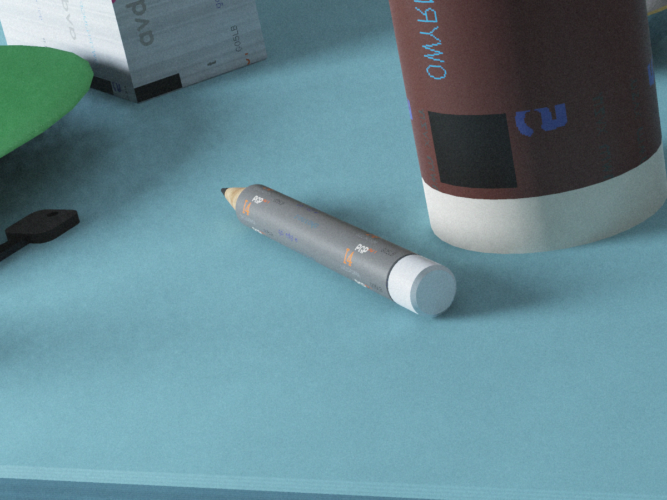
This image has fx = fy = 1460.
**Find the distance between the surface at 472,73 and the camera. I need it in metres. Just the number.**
0.355

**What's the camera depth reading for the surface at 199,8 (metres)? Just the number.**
0.588

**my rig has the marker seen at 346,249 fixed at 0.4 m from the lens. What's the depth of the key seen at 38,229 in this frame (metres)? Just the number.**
0.494

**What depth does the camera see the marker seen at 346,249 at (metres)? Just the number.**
0.4

